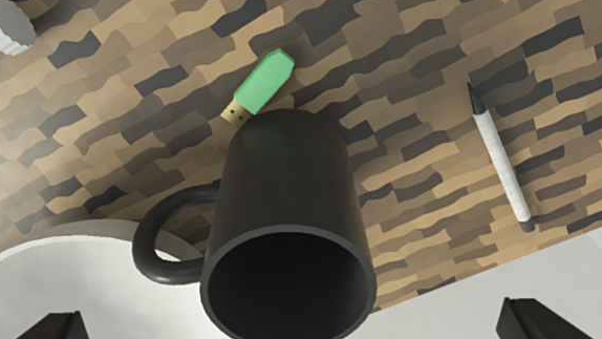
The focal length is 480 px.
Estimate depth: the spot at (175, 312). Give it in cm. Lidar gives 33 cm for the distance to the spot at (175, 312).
33 cm
